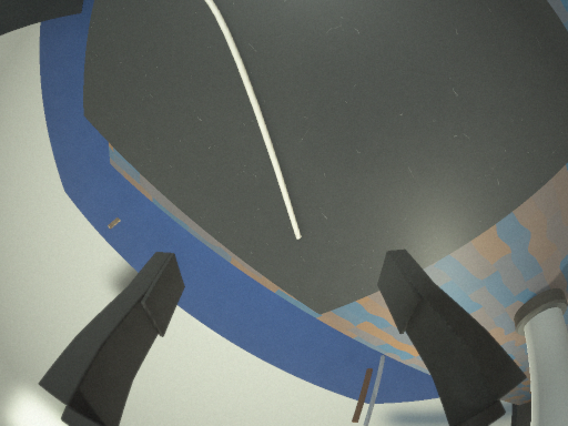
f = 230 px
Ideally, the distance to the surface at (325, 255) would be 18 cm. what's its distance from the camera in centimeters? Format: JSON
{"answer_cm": 24.5}
